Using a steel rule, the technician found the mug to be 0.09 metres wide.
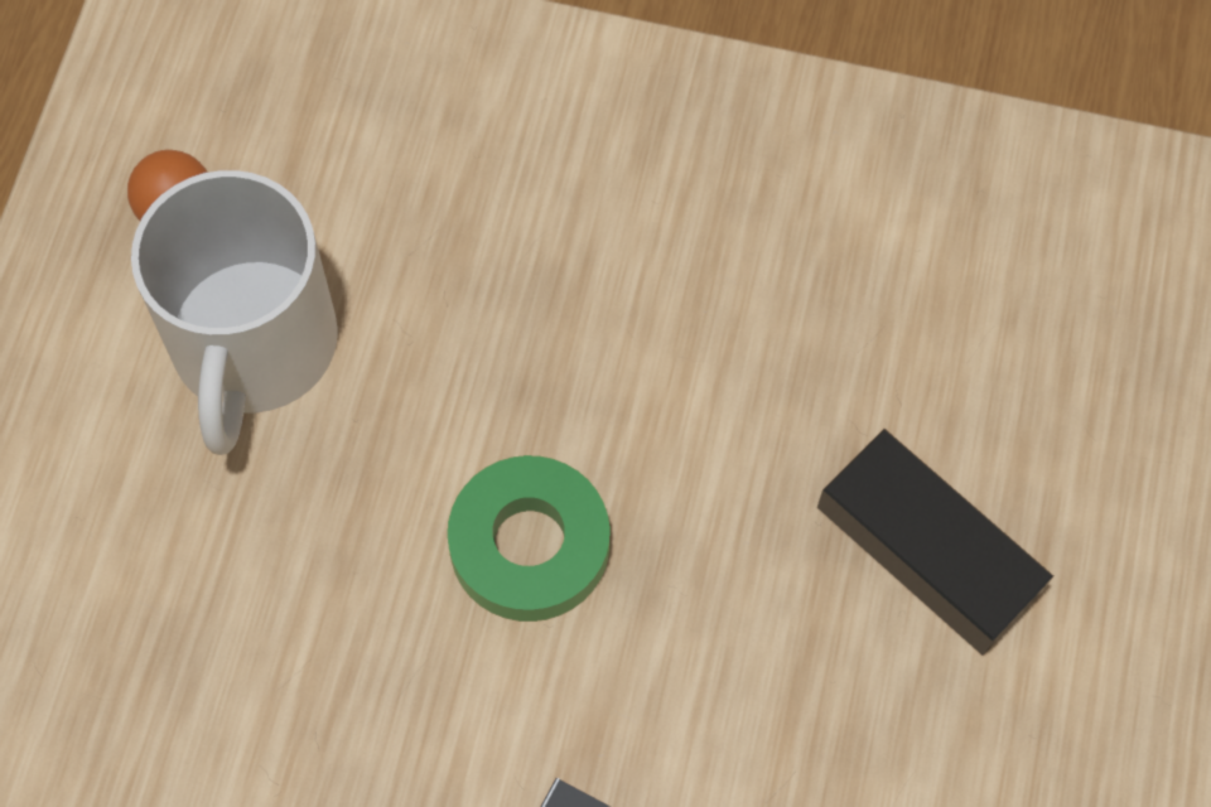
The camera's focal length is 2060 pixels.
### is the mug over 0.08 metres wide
Yes.

